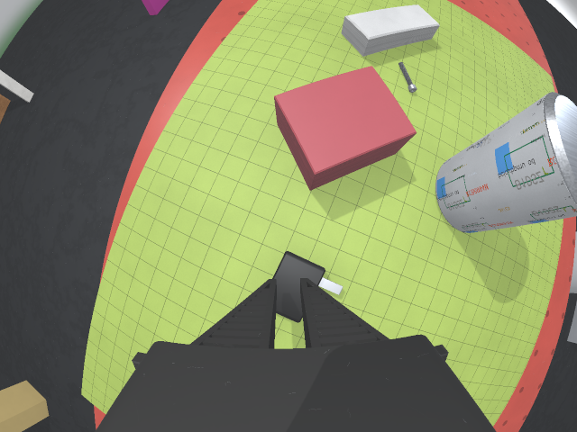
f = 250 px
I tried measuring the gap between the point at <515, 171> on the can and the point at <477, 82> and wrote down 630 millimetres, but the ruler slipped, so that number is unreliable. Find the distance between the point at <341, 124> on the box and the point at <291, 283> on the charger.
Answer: approx. 105 millimetres
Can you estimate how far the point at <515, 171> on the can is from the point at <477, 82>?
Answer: approx. 188 millimetres
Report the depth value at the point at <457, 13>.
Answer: approx. 216 millimetres
